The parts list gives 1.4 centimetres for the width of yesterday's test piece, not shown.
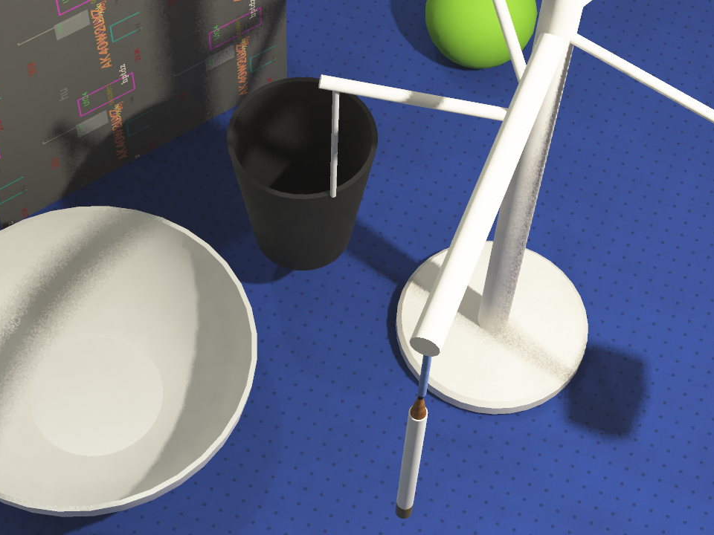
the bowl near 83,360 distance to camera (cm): 91.5
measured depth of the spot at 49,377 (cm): 90.8
